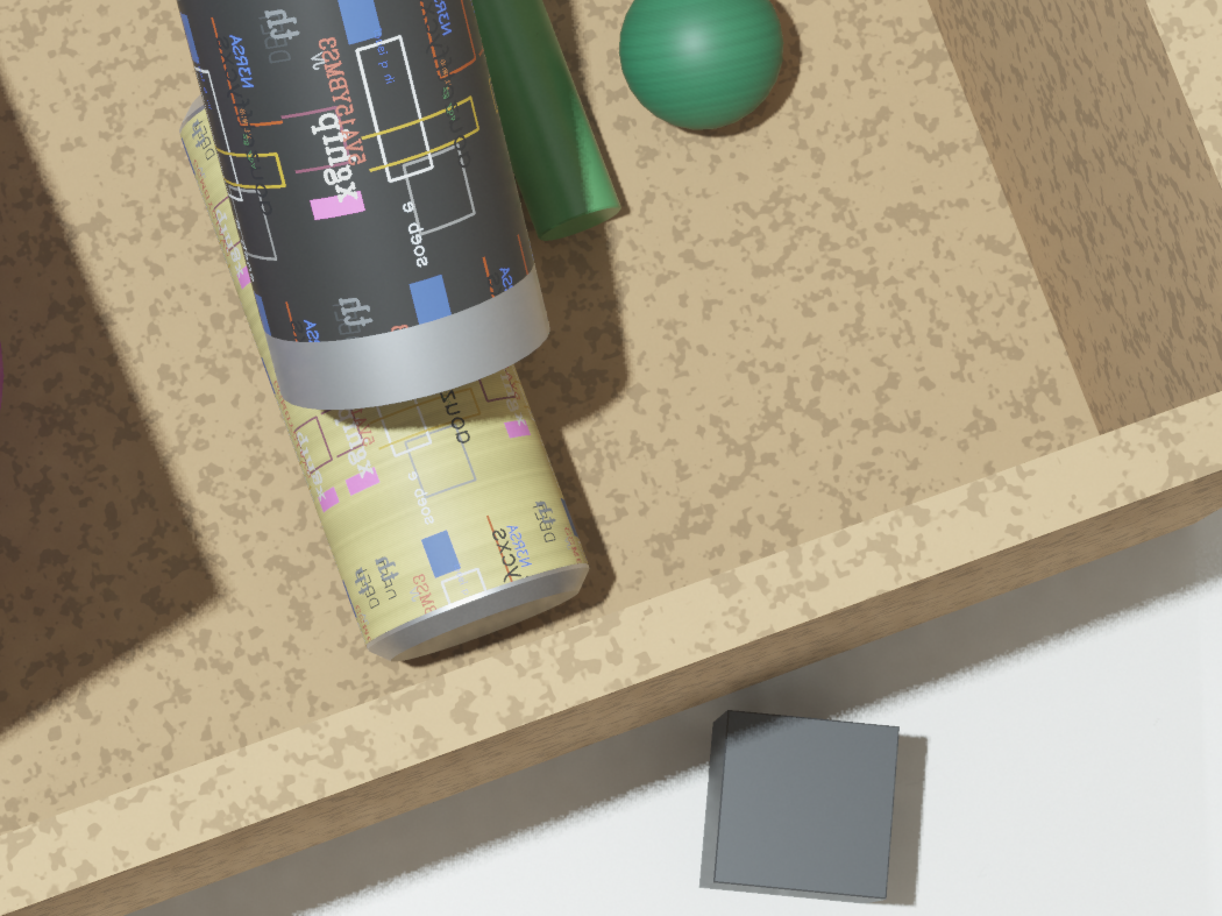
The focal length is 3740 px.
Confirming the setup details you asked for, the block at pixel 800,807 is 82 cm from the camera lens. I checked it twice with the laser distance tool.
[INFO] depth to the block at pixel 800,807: 82 cm
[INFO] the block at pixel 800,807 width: 4.1 cm
